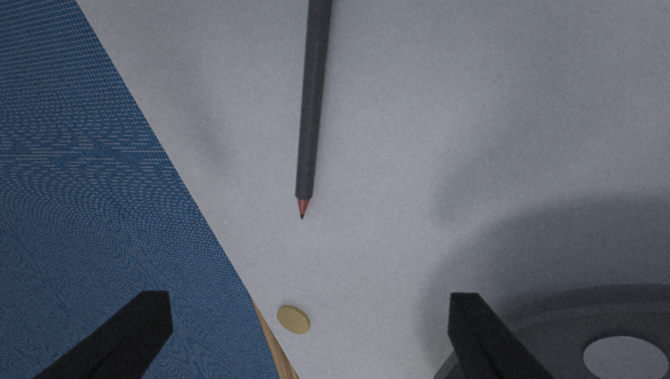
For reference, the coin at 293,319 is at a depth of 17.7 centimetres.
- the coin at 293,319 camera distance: 17.7 centimetres
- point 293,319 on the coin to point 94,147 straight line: 105.2 centimetres
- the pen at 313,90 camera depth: 11.2 centimetres
